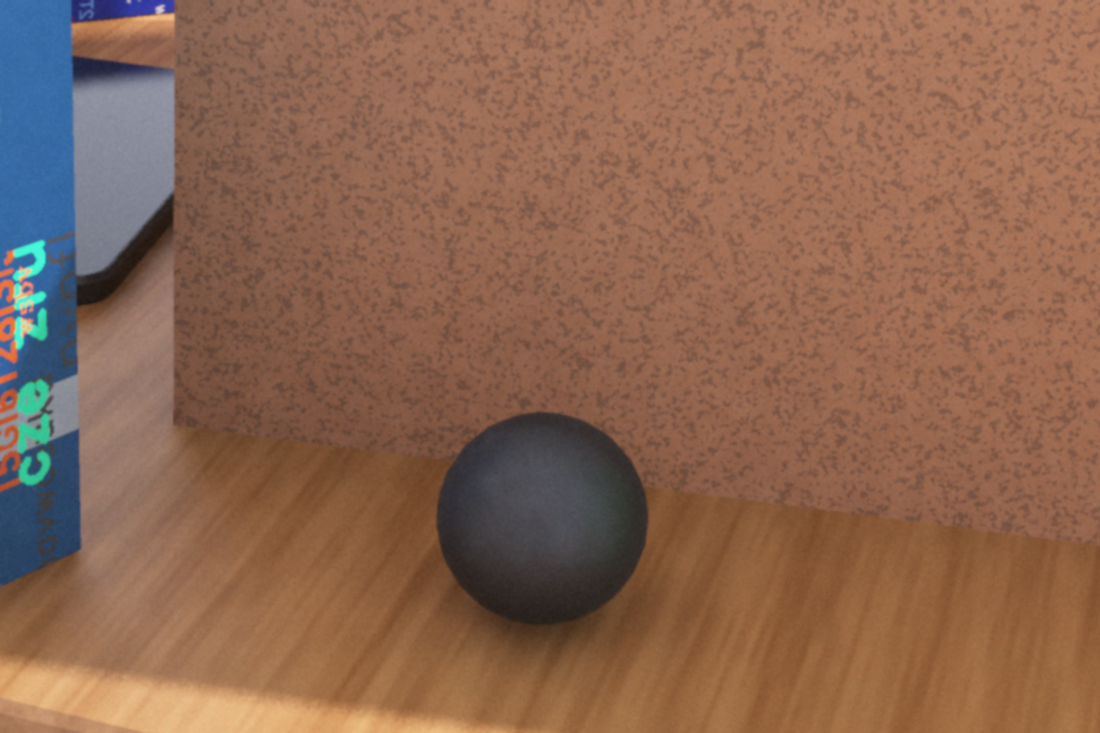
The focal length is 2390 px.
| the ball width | 42 mm |
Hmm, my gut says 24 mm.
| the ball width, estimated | 42 mm |
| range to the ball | 461 mm |
